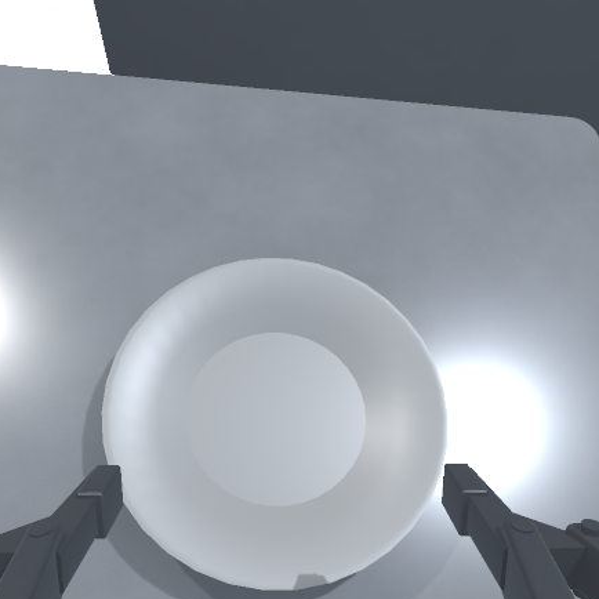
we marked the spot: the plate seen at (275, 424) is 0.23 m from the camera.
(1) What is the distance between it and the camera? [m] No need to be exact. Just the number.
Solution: 0.23
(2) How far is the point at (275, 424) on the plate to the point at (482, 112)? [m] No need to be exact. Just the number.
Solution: 0.24
